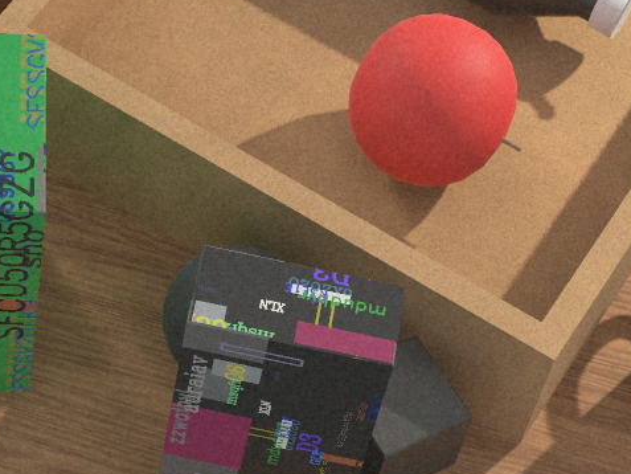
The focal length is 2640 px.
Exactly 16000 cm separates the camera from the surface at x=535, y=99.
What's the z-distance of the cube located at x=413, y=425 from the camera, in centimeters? 115.9 cm
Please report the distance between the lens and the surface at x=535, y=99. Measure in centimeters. It looks closer to 132 cm, so I'd double-check that 16000 cm.
